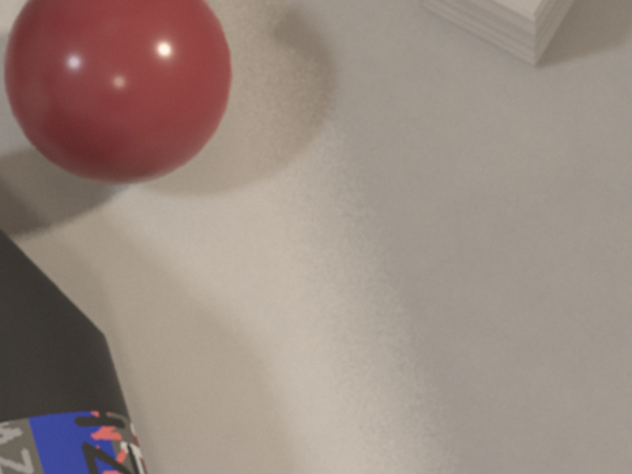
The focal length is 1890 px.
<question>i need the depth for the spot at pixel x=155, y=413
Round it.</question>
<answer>~37 centimeters</answer>
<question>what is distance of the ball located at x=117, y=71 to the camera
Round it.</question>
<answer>~34 centimeters</answer>
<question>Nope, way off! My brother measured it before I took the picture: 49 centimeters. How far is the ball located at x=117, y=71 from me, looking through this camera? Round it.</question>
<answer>49 centimeters</answer>
